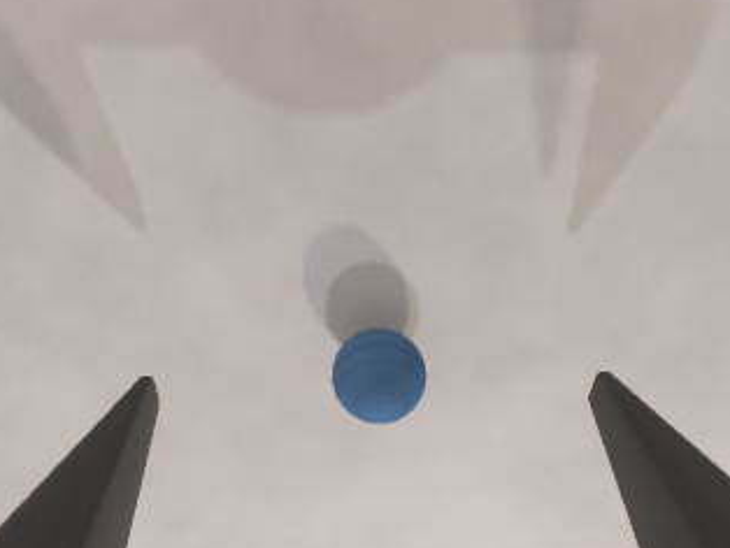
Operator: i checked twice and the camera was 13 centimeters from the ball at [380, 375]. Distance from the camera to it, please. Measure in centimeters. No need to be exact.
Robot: 13 centimeters
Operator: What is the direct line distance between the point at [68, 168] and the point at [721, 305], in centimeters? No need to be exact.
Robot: around 15 centimeters
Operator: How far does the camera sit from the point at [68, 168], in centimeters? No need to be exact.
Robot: around 12 centimeters
